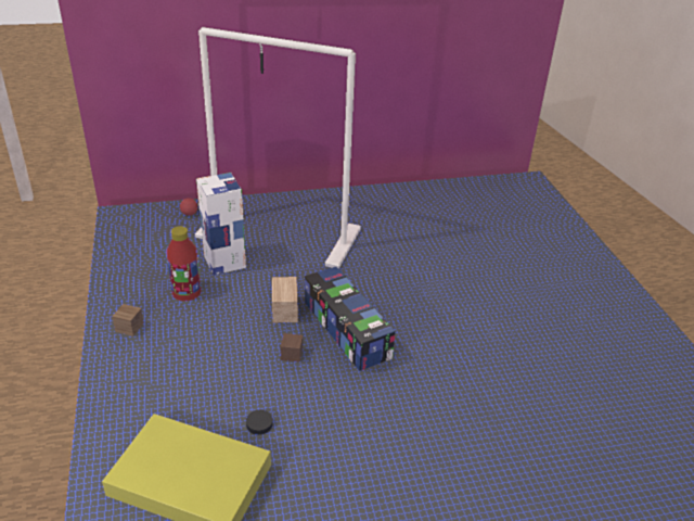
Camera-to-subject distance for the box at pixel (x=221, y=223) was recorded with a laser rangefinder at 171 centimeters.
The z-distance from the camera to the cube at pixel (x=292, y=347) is 153 centimeters.
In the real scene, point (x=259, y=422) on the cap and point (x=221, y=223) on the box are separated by 53 centimeters, point to point.
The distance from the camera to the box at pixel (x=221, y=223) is 171 centimeters.
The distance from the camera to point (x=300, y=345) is 154 centimeters.
